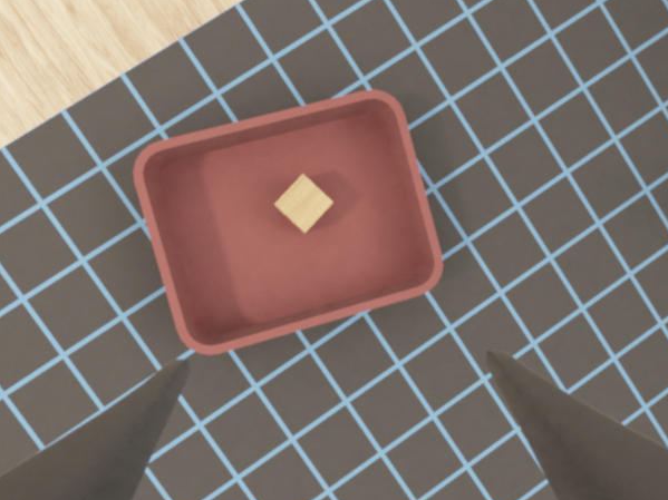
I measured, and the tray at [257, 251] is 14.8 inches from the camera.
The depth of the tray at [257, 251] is 14.8 inches.
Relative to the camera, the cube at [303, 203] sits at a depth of 13.6 inches.
